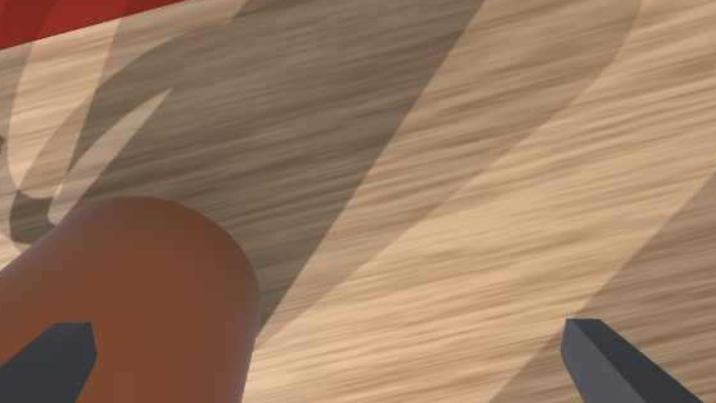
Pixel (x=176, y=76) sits 16.3 cm from the camera.
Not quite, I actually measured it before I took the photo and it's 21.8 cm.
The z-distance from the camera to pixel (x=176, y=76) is 21.8 cm.
